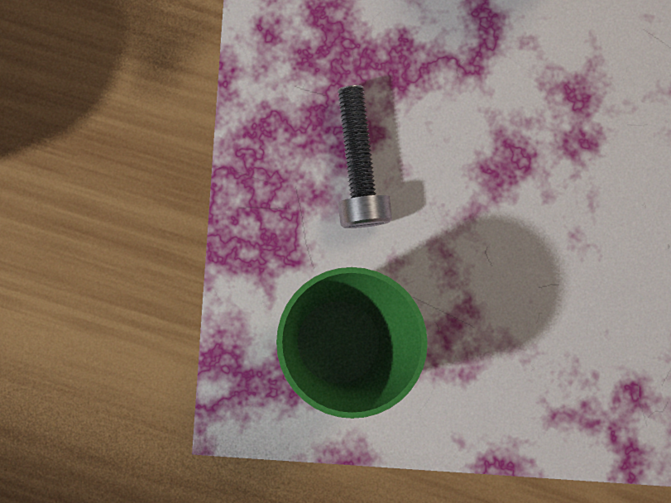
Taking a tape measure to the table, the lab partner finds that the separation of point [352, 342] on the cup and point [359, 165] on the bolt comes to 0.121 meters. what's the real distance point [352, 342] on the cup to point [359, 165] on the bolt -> 0.121 meters
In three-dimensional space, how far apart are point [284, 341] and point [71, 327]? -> about 0.17 meters
